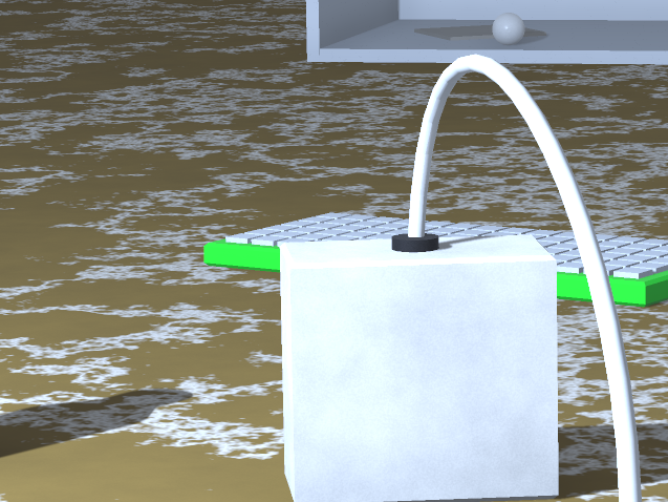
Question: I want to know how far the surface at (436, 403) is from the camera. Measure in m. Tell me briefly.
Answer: Depth: 1.356 meters.

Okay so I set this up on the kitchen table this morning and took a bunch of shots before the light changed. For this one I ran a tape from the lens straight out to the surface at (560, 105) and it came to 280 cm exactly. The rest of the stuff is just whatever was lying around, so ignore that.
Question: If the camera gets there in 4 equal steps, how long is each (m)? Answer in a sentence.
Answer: That would be 0.7 meters.

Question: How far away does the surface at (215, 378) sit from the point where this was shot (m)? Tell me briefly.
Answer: 1.655 meters.

